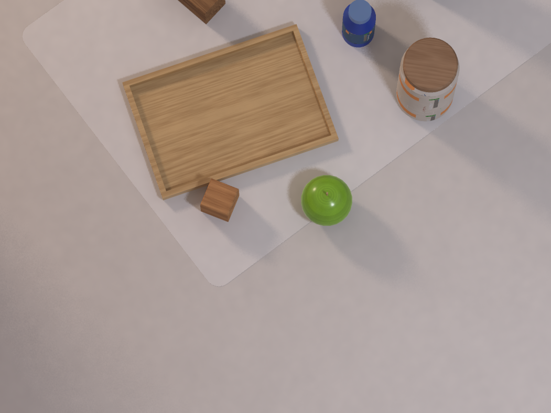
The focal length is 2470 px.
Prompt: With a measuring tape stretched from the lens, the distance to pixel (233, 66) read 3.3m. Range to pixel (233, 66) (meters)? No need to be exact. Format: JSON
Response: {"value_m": 3.3}

